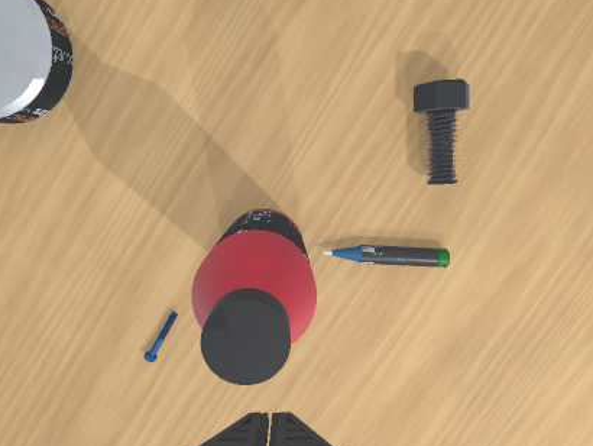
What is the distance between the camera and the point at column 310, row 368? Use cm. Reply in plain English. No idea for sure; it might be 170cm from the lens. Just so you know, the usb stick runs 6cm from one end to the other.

Its depth is about 31.4cm.

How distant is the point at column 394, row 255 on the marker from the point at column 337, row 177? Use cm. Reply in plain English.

Close to 6.6cm.

